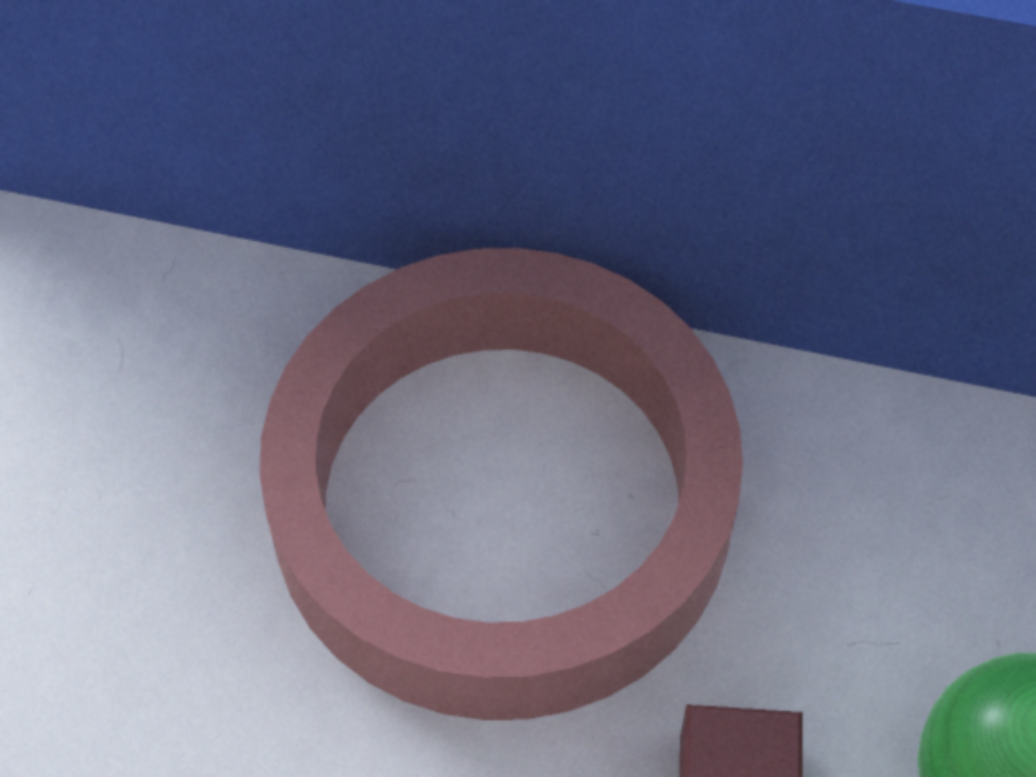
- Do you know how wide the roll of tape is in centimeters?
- 9.7 cm
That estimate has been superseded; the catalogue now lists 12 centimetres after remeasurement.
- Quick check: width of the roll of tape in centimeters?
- 12 cm
